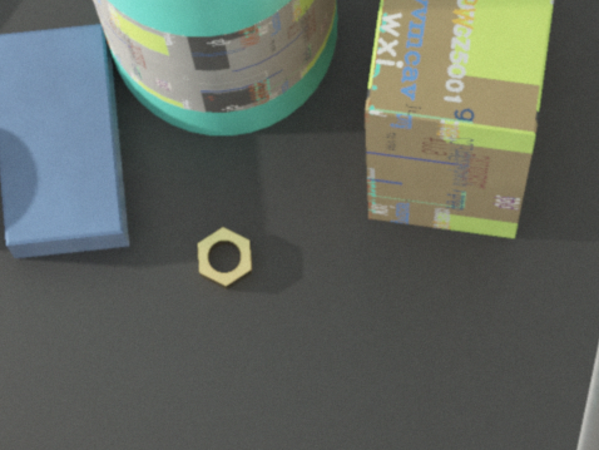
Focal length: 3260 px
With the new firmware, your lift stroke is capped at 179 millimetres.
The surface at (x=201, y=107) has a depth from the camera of 1201 millimetres.
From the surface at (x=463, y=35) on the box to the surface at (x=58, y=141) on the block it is 214 millimetres.
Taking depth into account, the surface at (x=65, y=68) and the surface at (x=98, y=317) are 95 millimetres apart.
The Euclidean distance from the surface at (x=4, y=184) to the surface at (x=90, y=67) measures 55 millimetres.
